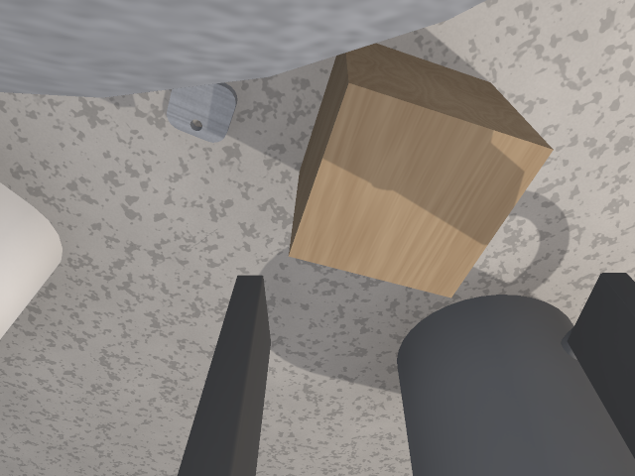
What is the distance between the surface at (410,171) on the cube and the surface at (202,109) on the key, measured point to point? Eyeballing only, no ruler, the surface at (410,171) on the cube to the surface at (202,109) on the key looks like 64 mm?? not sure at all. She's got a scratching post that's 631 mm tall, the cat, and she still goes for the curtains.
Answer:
76 mm
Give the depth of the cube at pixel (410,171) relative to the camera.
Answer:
103 mm
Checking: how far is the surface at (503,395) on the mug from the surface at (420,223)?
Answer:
84 mm
